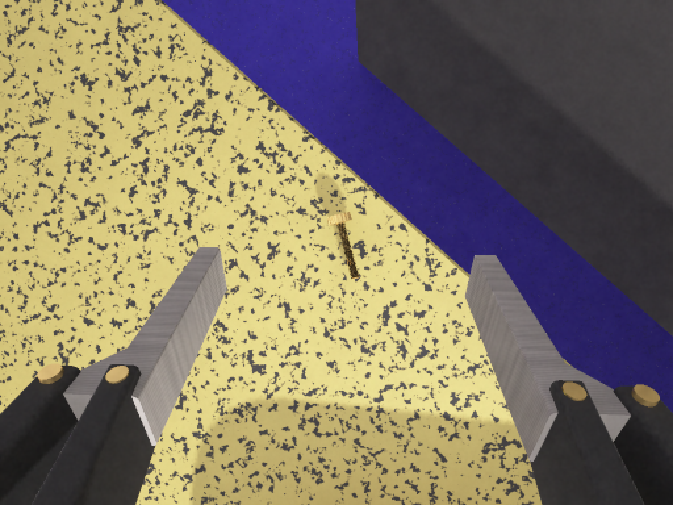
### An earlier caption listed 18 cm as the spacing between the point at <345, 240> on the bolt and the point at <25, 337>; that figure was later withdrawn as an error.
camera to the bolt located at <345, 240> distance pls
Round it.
23 cm

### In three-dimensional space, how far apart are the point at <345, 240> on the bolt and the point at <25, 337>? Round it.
22 cm

